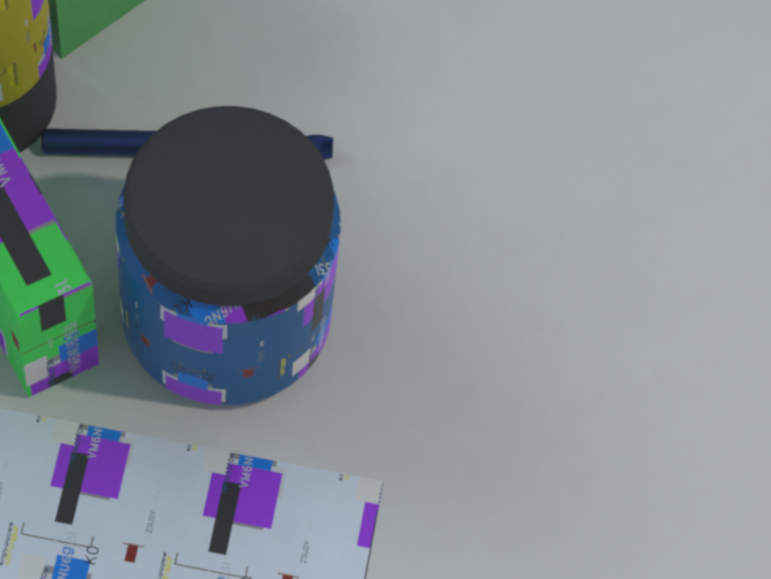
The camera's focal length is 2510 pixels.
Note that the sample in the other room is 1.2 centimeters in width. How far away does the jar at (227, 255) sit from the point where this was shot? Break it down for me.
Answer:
Physical span ≈ 7.6 cm
Edges: (117, 255), (337, 255)
Span in pixels = 337 − 117 = 220 px
Distance from the camera = focal length × physical span / span in pixels = 2510 × 7.6 / 220 = 86.7 cm
